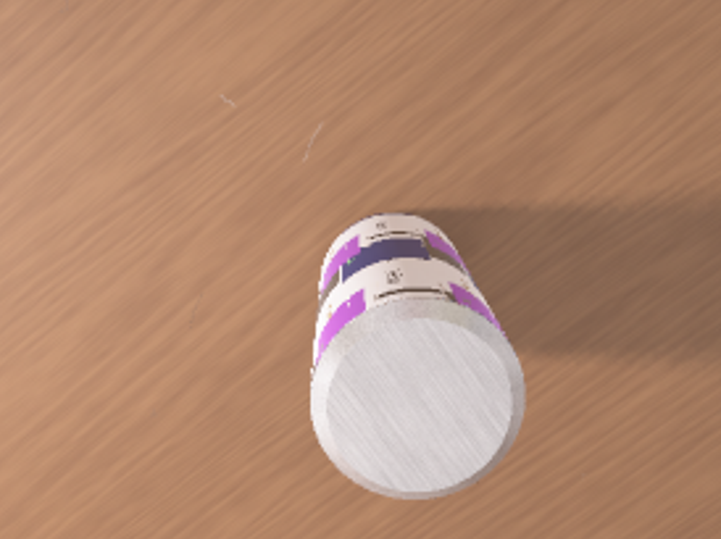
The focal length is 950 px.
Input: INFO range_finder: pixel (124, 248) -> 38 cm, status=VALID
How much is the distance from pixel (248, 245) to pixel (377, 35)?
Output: Straight line: 9.4 cm.
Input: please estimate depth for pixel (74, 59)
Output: The camera is 36.4 cm from pixel (74, 59).
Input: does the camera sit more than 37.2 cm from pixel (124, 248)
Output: Yes.
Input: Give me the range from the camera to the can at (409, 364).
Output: It's 24.2 cm away.
